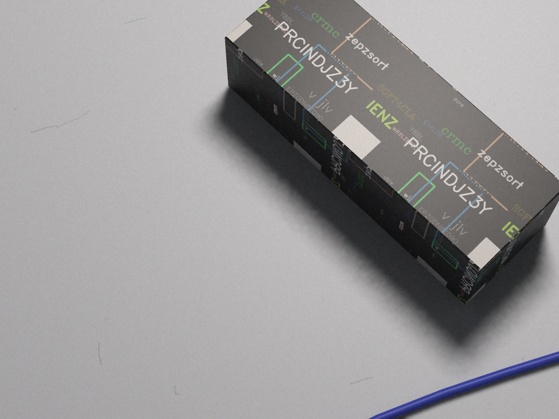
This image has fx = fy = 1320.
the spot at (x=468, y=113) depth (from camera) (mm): 762
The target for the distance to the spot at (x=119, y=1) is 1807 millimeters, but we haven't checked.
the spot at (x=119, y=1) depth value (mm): 863
